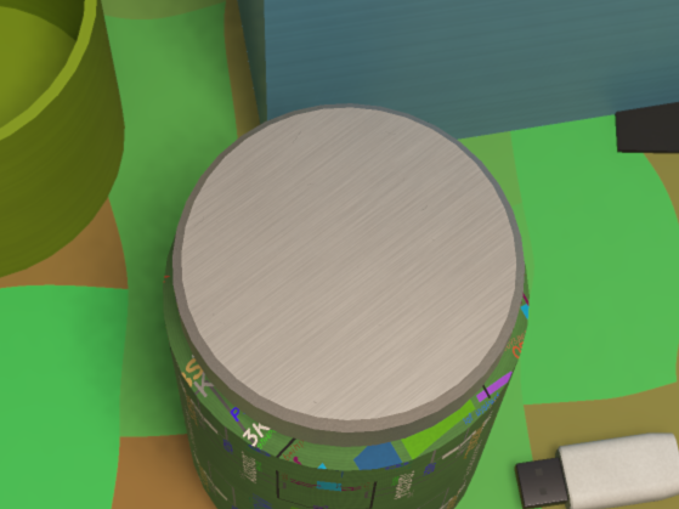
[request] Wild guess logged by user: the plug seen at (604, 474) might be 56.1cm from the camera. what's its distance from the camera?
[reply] 46.8cm
